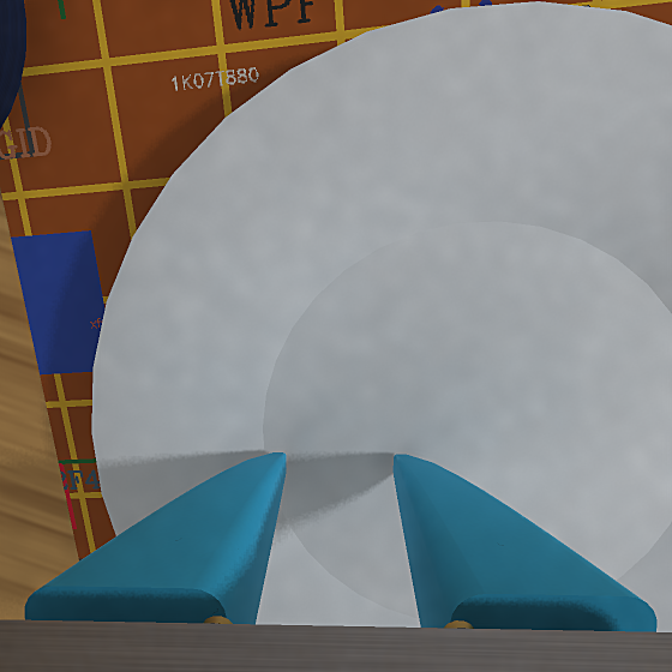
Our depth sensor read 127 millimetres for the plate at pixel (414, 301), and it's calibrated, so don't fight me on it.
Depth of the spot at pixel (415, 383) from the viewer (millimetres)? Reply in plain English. That's 132 millimetres.
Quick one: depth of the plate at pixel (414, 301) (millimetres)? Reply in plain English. The depth is 127 millimetres.
